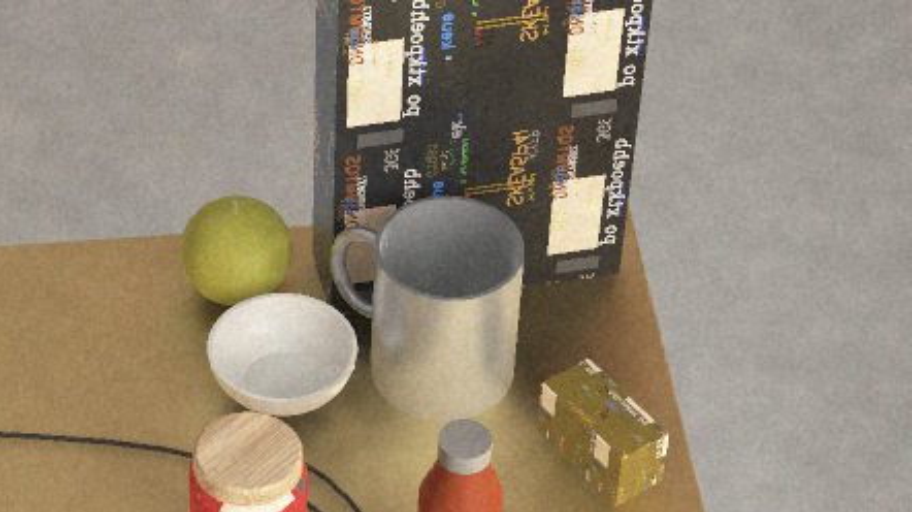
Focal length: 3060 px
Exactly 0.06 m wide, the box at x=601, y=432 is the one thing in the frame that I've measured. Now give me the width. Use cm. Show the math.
Physical size = 6.0 cm (as stated)
Answer: 6.0 cm
